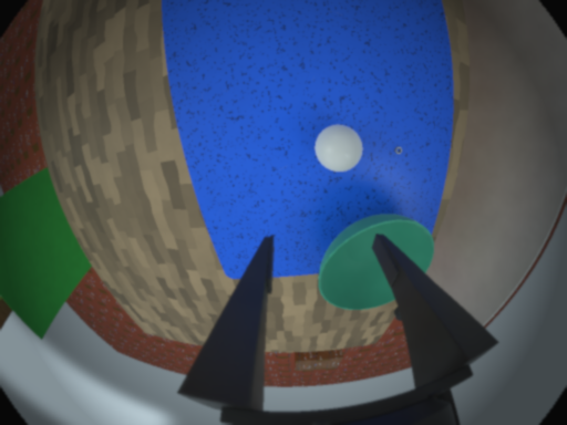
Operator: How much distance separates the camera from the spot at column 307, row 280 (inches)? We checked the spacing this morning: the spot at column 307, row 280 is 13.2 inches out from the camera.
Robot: 13.2
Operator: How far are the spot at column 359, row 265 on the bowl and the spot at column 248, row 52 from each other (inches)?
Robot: 13
